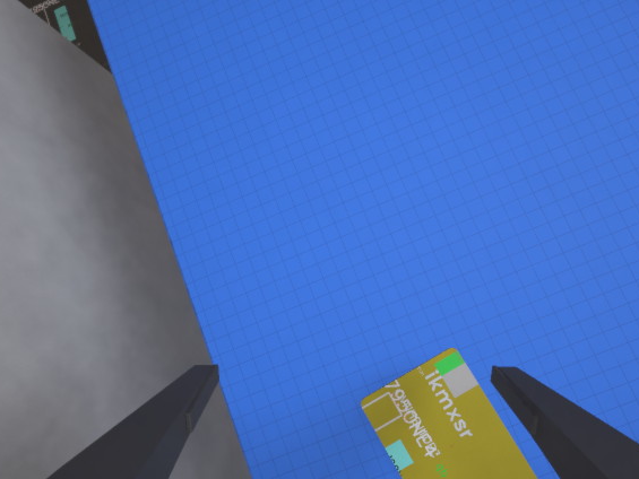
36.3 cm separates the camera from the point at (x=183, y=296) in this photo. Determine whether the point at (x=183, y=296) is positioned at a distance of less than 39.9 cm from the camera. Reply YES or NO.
YES.
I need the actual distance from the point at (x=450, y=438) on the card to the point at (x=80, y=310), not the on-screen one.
Roughly 24.2 cm.
